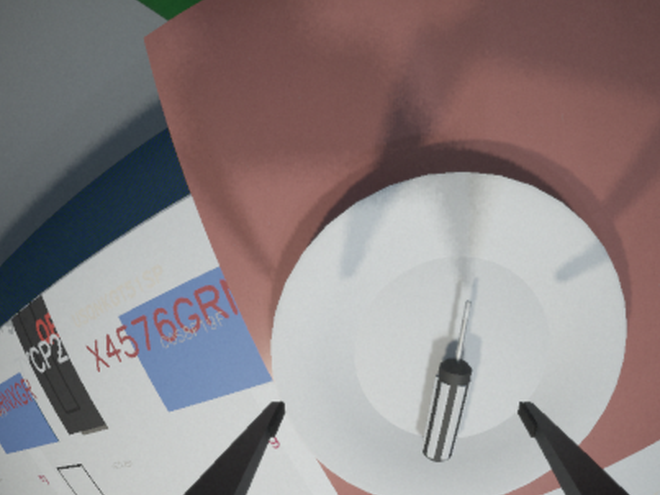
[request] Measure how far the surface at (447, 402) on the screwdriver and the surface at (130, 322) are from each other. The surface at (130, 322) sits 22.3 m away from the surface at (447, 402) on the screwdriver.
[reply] Roughly 22.3 centimetres. The 22.3 m figure must have the wrong number or unit.
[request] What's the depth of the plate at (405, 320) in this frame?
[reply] 21.3 centimetres.
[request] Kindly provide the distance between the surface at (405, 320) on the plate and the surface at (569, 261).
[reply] 10.1 centimetres.
